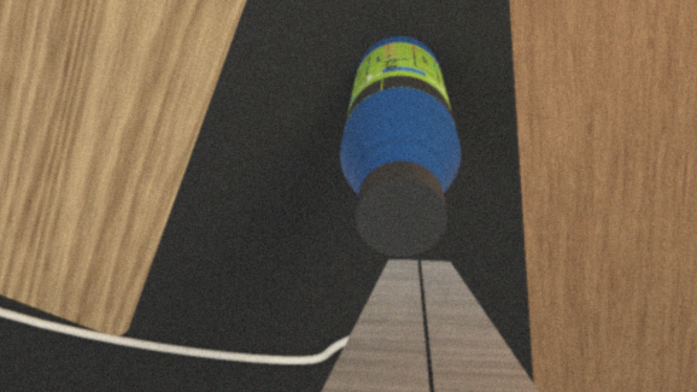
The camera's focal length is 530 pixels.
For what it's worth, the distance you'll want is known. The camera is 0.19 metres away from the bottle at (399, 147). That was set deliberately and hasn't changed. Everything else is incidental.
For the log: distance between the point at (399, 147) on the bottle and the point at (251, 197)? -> 0.2 metres
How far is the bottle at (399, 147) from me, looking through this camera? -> 0.19 metres
